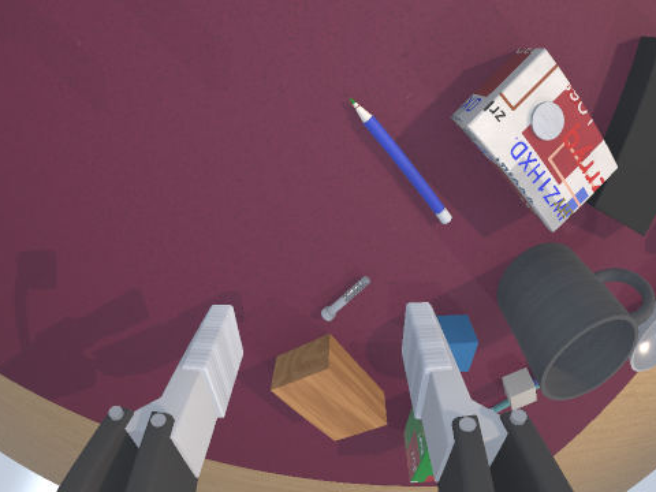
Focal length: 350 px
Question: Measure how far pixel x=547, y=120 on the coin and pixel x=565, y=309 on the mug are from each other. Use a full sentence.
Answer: The straight-line distance between pixel x=547, y=120 on the coin and pixel x=565, y=309 on the mug is 4 inches.

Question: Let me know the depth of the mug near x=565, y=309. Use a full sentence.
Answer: The depth of the mug near x=565, y=309 is 6.4 inches.

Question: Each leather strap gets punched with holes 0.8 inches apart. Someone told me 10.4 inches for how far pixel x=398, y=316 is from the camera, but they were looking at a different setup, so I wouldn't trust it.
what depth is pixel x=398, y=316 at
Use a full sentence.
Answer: The scene depth at pixel x=398, y=316 is 9.8 inches.

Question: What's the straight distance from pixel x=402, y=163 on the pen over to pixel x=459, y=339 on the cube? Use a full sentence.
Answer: From pixel x=402, y=163 on the pen to pixel x=459, y=339 on the cube it is 4.9 inches.

